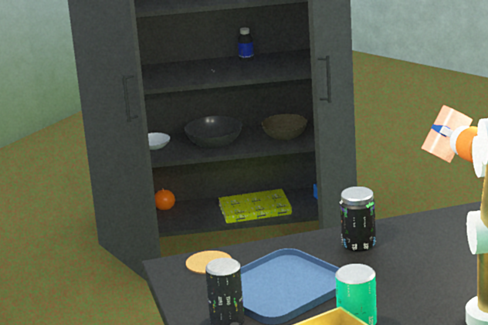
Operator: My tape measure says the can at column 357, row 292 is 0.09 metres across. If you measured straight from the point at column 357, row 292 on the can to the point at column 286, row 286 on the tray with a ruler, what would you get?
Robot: 0.31 metres
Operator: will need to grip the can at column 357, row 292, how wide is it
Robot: 0.09 metres
